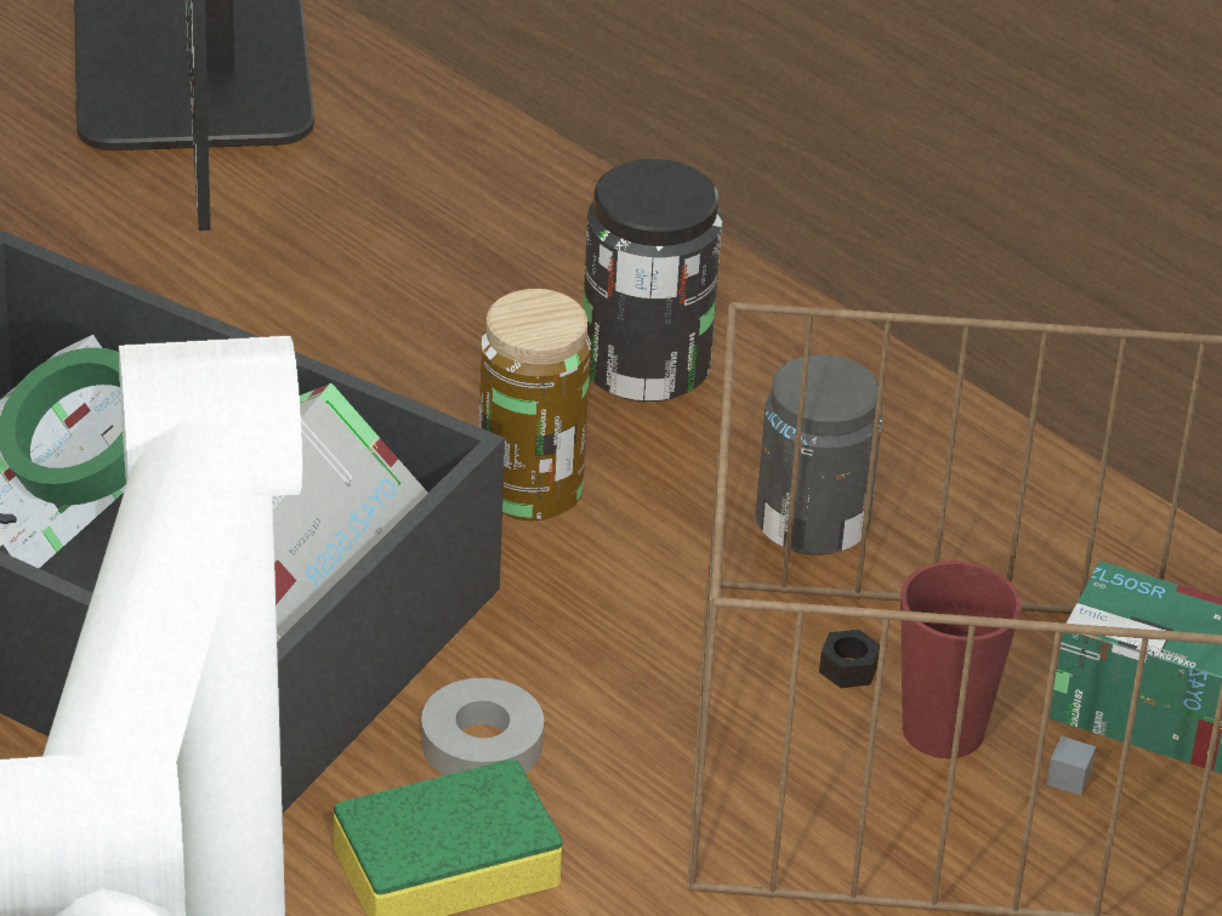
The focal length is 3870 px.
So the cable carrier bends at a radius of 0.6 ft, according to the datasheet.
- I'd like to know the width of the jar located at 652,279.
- 0.3 ft
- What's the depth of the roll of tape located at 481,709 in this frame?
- 7.5 ft
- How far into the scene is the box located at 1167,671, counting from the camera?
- 7.4 ft
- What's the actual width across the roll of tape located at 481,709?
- 0.2 ft
